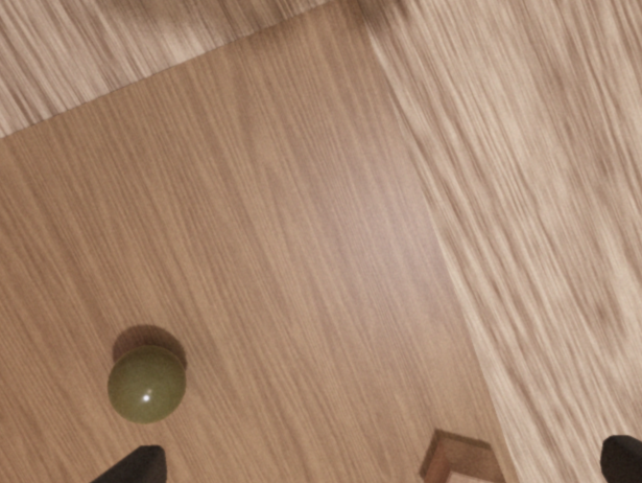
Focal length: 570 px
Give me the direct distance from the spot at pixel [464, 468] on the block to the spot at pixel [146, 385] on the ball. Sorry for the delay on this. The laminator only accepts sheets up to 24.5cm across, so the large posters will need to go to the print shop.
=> Around 19cm
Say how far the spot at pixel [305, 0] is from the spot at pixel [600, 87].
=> Around 16.3cm
